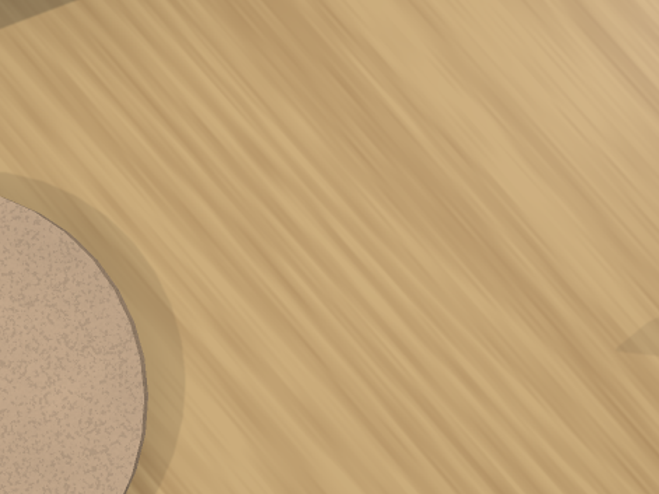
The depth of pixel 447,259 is 16 cm.
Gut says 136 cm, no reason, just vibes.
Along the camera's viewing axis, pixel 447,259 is 16 cm out.
